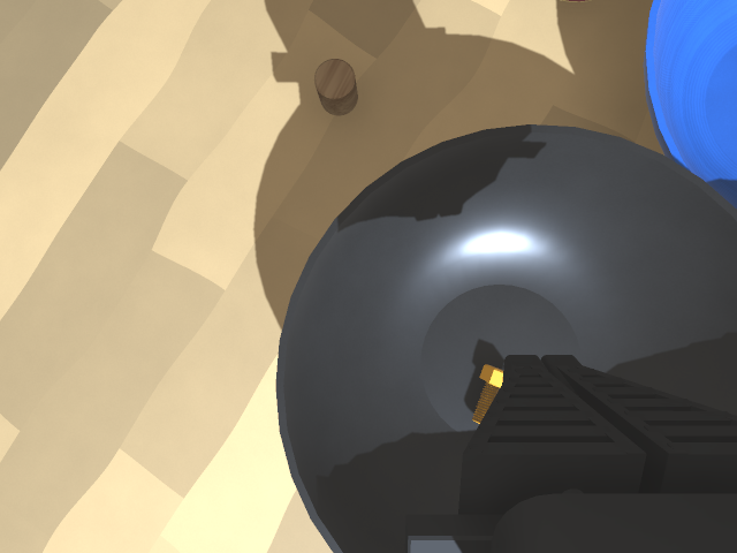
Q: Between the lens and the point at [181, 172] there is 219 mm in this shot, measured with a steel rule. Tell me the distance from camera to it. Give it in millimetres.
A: 219 mm
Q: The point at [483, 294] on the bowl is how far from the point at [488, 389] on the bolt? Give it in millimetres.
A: 40 mm
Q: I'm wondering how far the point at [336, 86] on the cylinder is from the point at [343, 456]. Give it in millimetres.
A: 149 mm
